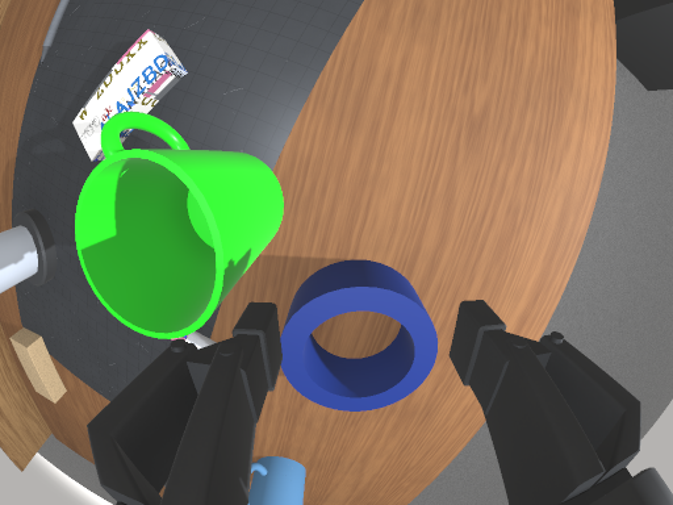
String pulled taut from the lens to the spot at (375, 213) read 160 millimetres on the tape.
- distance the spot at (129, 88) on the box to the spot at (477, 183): 212 millimetres.
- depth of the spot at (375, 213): 160 millimetres.
